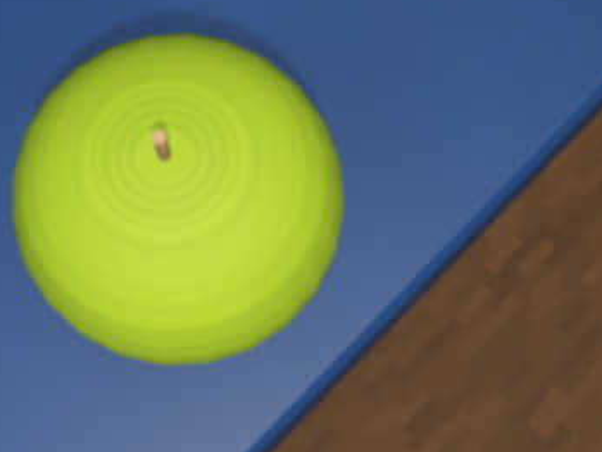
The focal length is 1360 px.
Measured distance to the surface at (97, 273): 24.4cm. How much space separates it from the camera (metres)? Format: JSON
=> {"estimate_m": 0.244}
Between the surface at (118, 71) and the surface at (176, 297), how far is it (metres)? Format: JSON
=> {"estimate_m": 0.043}
